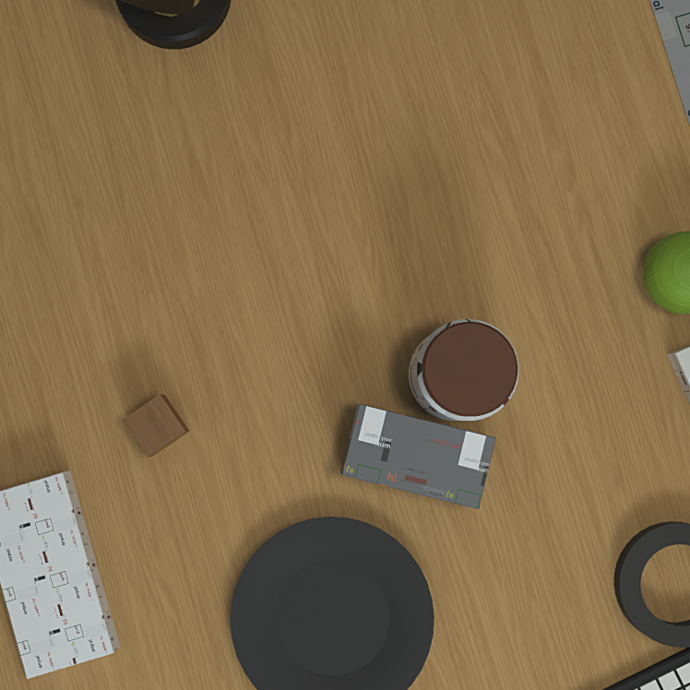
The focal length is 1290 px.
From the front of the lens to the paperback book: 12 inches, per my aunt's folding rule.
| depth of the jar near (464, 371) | 44 inches |
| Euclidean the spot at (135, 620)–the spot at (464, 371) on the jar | 16 inches |
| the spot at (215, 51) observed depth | 50 inches |
